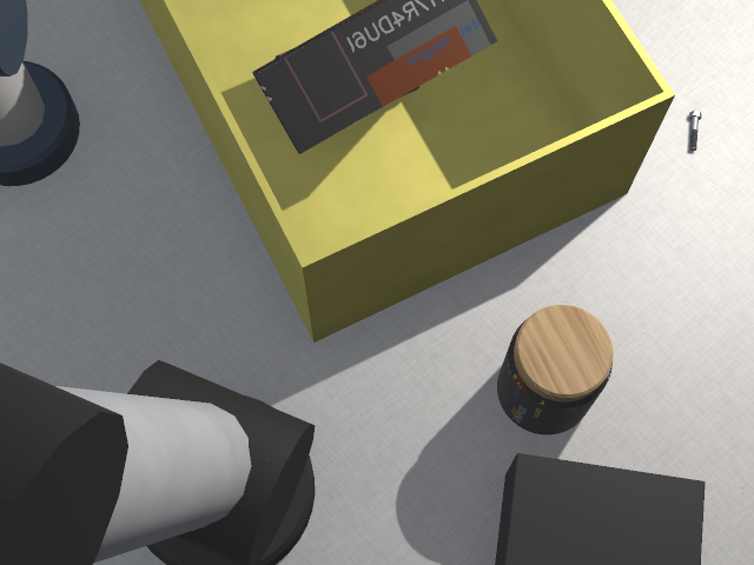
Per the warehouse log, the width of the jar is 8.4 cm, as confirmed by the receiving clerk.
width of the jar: 8.4 cm
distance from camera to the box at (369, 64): 98.8 cm
